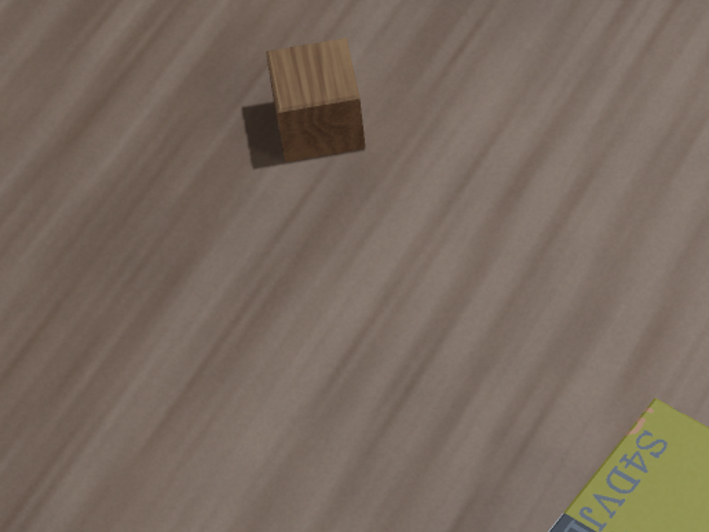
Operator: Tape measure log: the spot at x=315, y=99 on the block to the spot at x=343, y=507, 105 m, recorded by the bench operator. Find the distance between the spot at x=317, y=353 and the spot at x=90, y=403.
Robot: It comes to 54 mm.
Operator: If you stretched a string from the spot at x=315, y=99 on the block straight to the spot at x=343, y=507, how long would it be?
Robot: About 105 mm, going by the photo. Is 105 m a typo?
